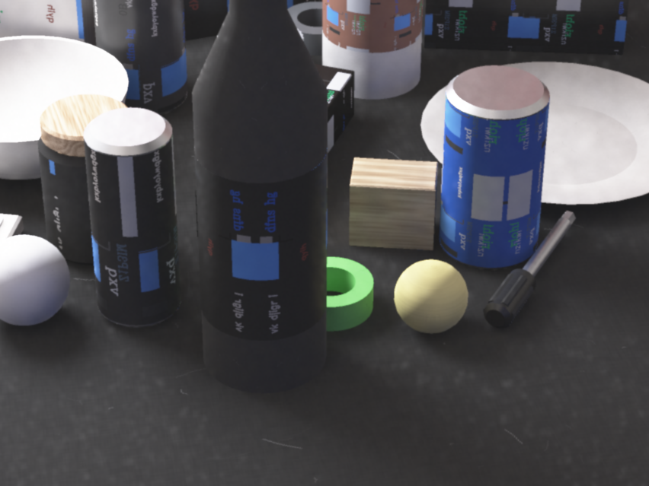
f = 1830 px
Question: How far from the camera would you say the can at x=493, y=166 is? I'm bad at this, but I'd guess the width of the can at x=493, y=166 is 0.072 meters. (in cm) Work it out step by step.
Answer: Actual span ≈ 6.5 cm
Endpoints: (443, 165), (543, 170)
Span in pixels = sqrt((543 - 443)^2 + (170 - 165)^2) = 100 px
Depth = focal length * actual span / span in pixels = 1830 * 6.5 / 100 = 119.0 cm
